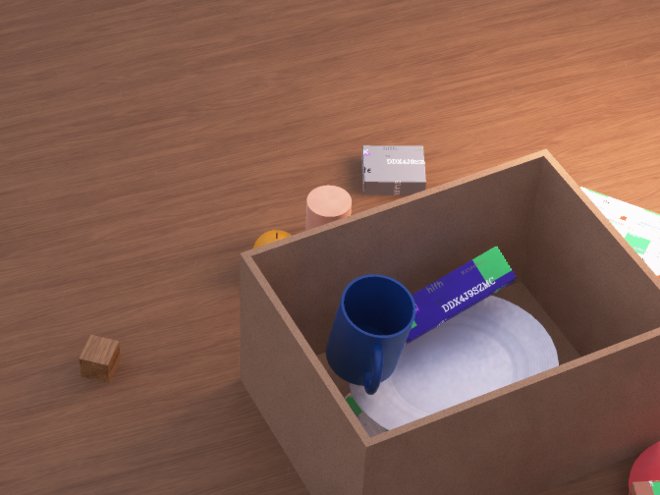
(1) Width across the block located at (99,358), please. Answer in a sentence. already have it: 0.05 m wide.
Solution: It's 0.05 m.
